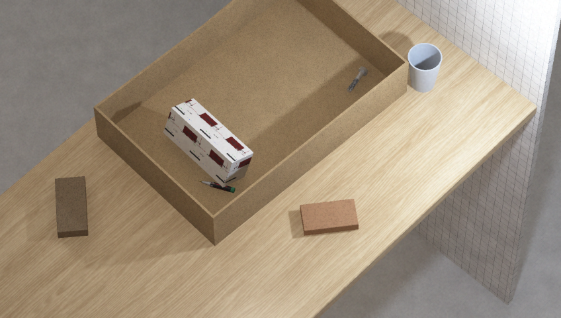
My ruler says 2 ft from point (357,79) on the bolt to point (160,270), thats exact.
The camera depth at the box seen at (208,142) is 14.6 ft.
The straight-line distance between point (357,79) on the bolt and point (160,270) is 2 ft.
